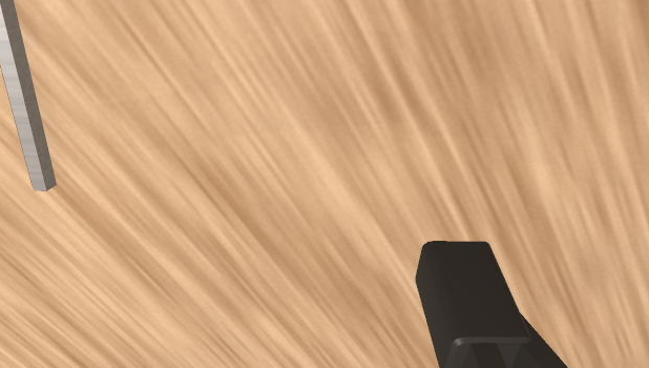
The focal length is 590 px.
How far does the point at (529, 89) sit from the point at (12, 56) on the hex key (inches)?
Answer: 3.3
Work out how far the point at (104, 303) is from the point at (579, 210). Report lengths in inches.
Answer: 3.9
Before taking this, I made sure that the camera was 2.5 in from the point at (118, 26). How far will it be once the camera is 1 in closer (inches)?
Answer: 1.5
